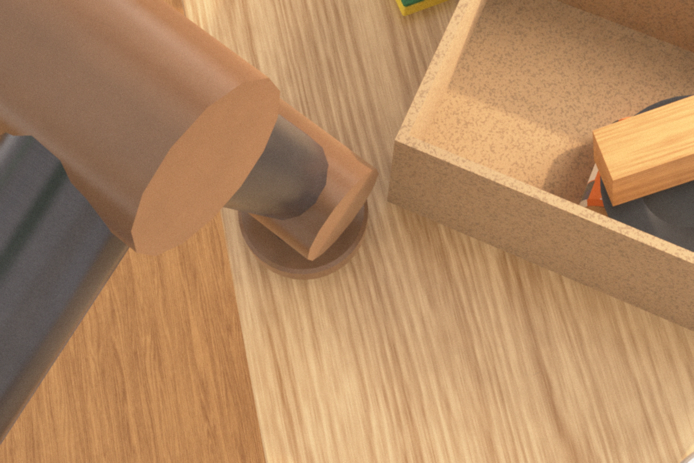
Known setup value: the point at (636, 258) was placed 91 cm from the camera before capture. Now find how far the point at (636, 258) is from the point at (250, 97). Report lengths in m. I get 0.602 meters.
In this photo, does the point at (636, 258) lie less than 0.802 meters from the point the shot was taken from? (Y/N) N
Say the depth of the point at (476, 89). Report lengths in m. Depth: 1.158 meters.
